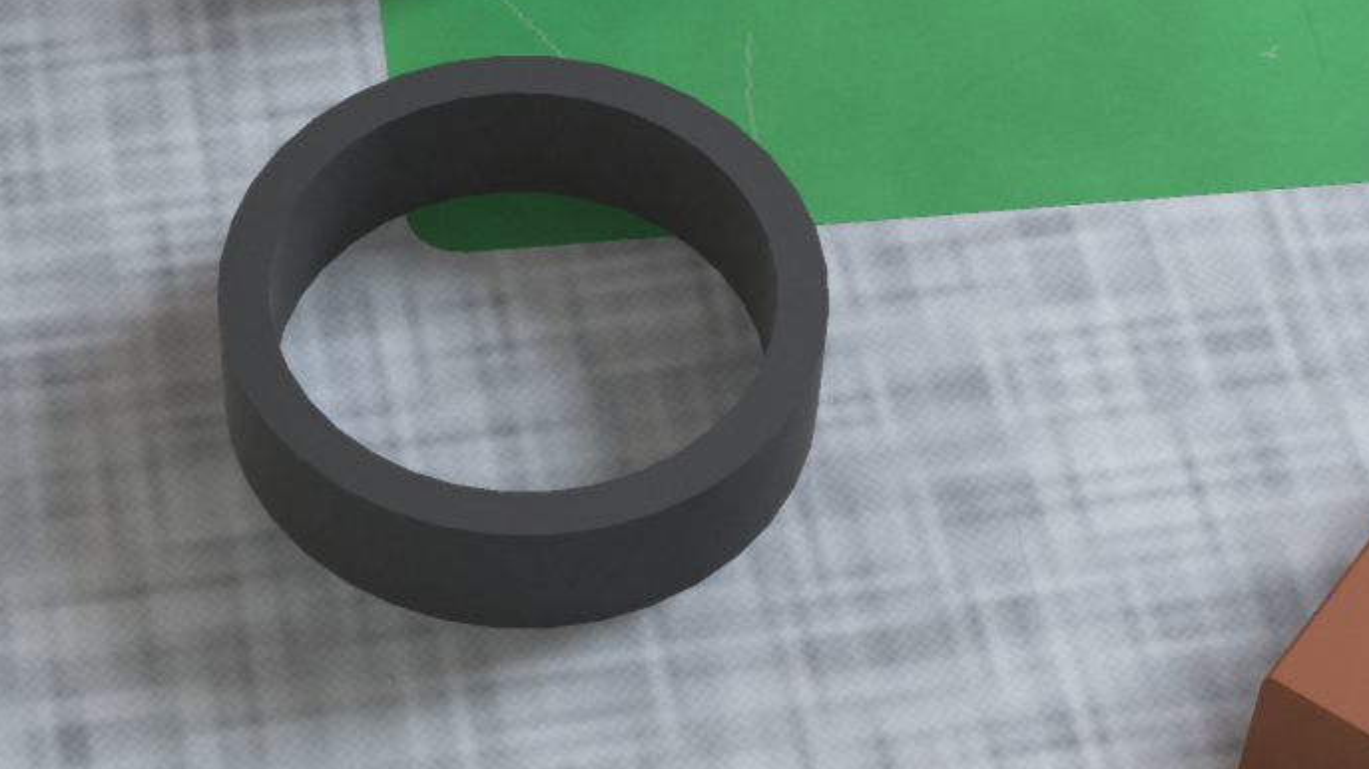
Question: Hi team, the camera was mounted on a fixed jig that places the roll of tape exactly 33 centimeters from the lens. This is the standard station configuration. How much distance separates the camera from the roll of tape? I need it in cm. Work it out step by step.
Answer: Distance from the camera = 33.0 cm (given)
No estimate is needed, so the answer is 33.0 cm.
